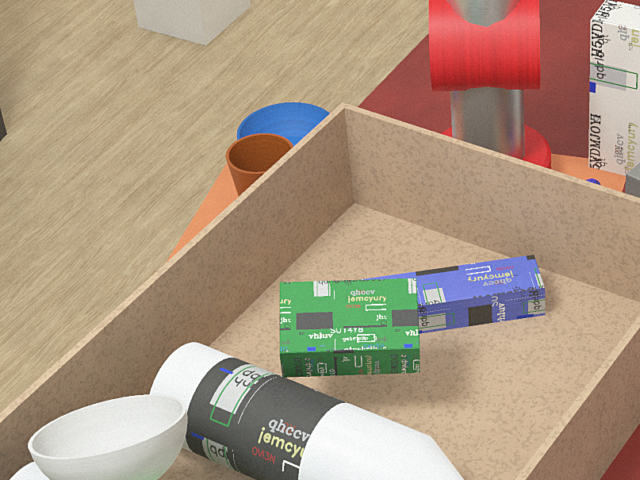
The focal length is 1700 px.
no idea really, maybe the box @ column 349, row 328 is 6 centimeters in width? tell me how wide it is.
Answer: 8 centimeters
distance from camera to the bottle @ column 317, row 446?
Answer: 136 centimeters
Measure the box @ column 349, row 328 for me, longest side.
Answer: 12 centimeters
